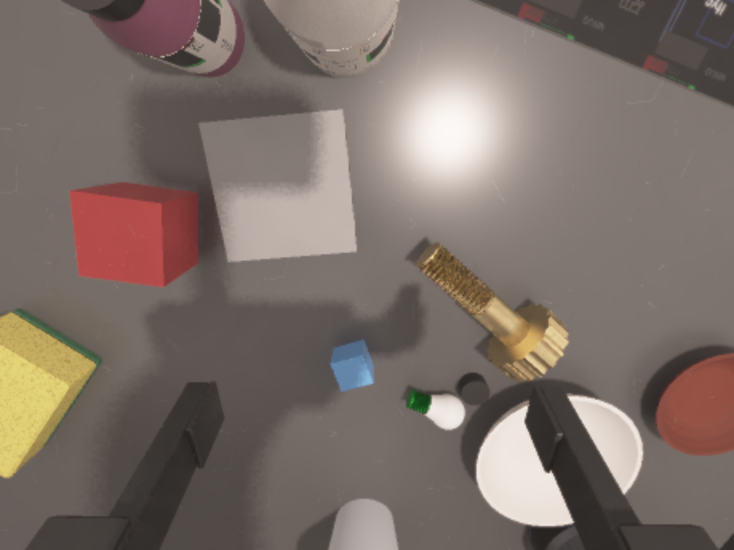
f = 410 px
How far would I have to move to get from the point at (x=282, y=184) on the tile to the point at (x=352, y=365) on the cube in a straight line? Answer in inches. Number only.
4.8
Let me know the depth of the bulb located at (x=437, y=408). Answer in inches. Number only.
10.8
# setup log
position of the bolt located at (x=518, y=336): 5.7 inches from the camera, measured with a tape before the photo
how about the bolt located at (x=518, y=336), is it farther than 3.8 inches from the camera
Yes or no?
yes
